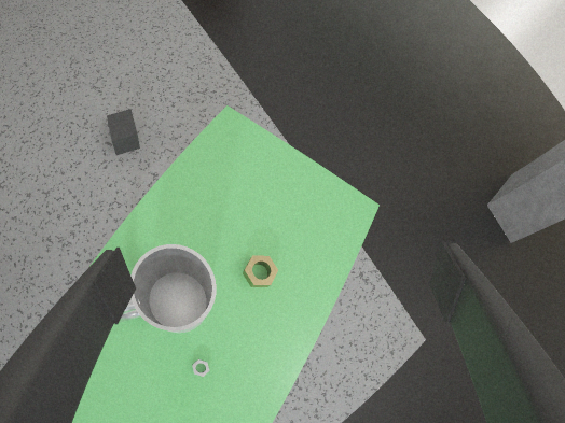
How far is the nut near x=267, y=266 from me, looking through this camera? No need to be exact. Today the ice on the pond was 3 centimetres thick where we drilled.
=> about 36 centimetres
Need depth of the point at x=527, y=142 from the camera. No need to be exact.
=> about 212 centimetres
